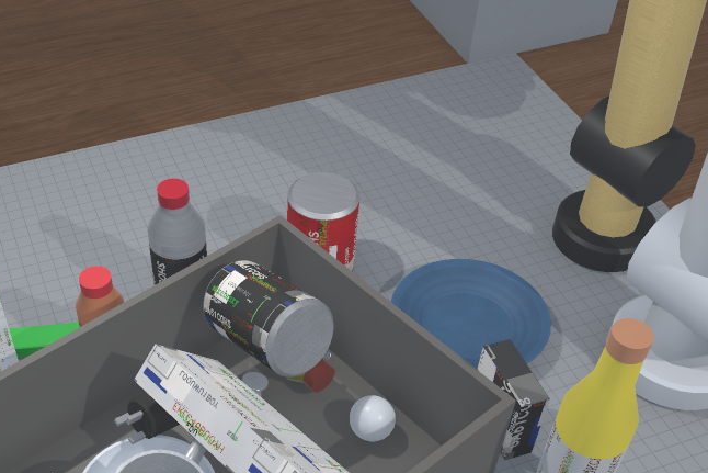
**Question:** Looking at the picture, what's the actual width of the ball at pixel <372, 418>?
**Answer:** About 41 mm.

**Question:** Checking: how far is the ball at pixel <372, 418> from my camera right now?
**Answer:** About 888 mm.

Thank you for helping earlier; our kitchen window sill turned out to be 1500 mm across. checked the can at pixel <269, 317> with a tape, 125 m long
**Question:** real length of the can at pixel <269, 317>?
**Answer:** Roughly 125 mm. The 125 m figure must have the wrong number or unit.

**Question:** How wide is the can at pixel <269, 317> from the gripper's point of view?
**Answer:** About 69 mm.

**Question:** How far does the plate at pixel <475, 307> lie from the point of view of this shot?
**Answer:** About 1035 mm.

